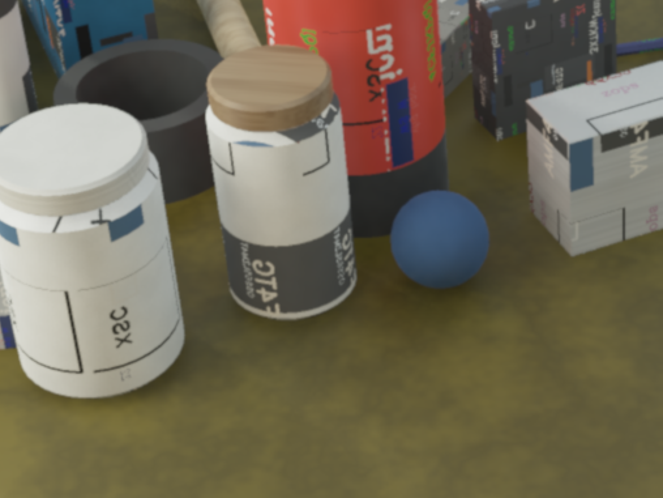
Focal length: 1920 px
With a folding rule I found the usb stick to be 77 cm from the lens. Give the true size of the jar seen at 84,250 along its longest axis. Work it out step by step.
Distance from the camera ≈ 91.5 cm
Endpoints: (60, 106), (105, 396)
Span in the image = √((105 - 60)² + (396 - 106)²) = 293 px
Real span = distance from the camera × span in the image / focal length = 91.5 × 293 / 1920 = 14.0 cm
